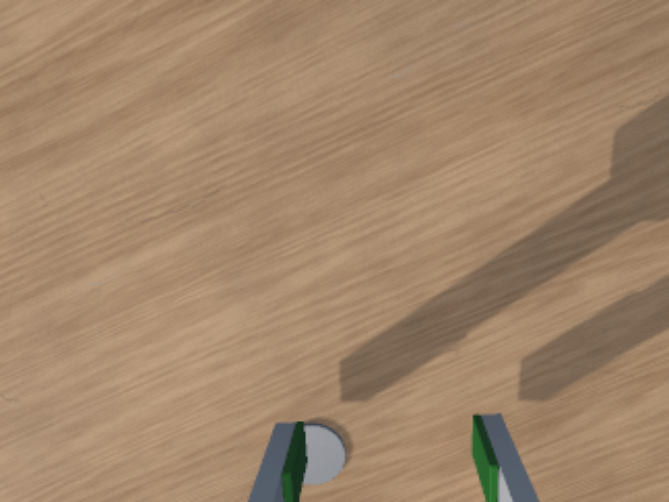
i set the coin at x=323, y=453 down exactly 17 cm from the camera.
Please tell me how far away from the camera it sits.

17 cm

